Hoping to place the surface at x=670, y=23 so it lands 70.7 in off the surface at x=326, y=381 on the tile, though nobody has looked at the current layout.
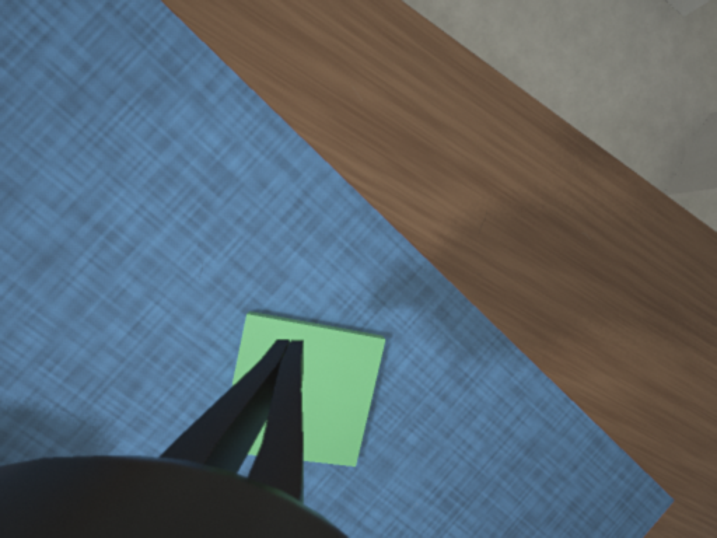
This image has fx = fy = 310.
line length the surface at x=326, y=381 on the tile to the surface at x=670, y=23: 77.1 in
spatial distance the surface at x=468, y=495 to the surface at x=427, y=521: 1.3 in
